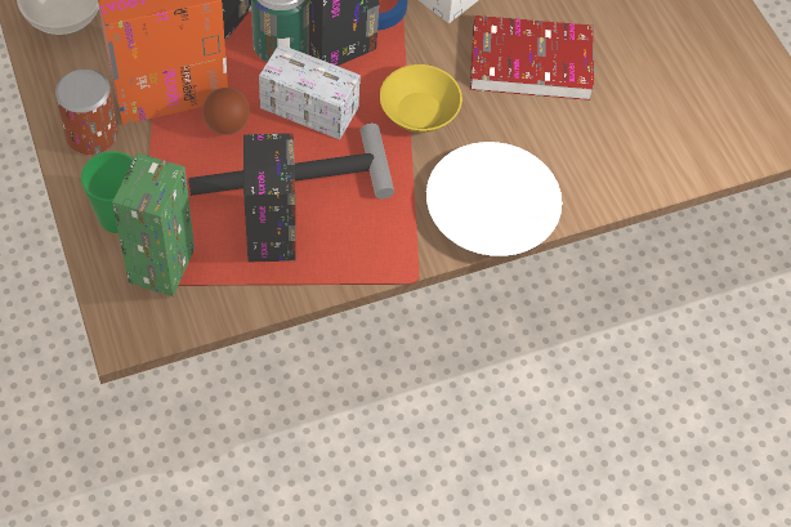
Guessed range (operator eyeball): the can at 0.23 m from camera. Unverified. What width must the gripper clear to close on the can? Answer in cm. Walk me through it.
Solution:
Depth ≈ 195.8 cm
Endpoints: (61, 116), (113, 107)
Span in the image = √((113 − 61)² + (116 − 107)²) = 53 px
Focal length ≈ 1440 px
Real span = depth × span in the image / focal length = 195.8 × 53 / 1440 = 7.2 cm
